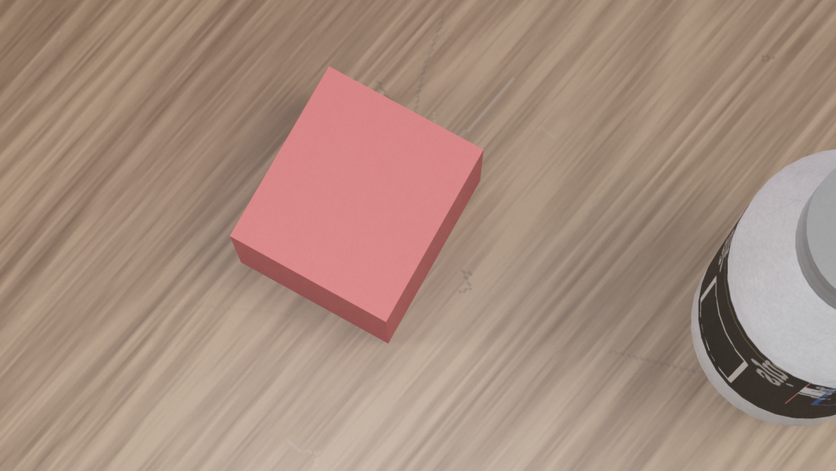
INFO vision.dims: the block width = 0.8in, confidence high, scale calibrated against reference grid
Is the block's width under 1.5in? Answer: Yes.
